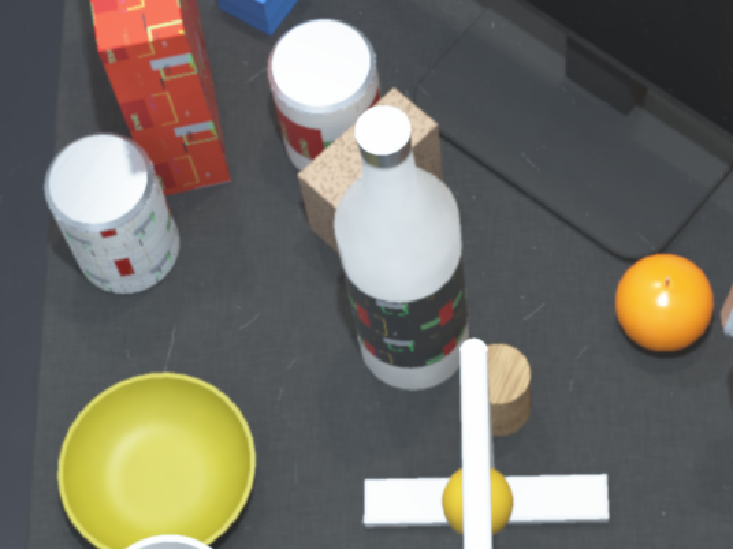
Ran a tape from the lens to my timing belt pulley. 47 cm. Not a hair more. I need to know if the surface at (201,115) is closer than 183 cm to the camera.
Yes

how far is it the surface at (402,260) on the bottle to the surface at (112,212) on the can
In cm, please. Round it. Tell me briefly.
Around 23 cm, point to point.

